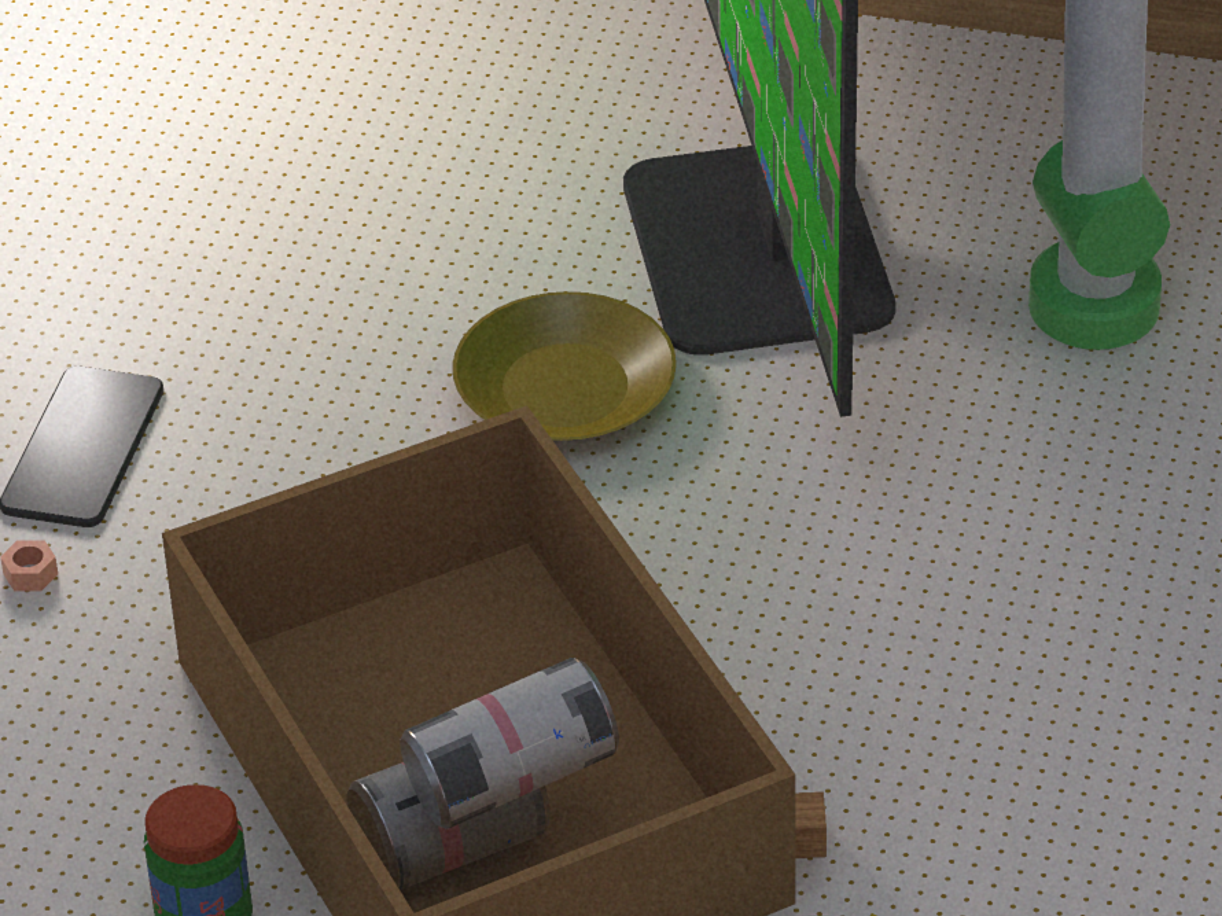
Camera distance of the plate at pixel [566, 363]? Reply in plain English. Close to 3.08 m.
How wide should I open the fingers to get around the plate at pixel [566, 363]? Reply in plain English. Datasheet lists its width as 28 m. Roughly 0.16 m. The 28 m figure must have the wrong number or unit.
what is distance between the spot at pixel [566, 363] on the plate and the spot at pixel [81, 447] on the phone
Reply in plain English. Around 0.35 m, point to point.
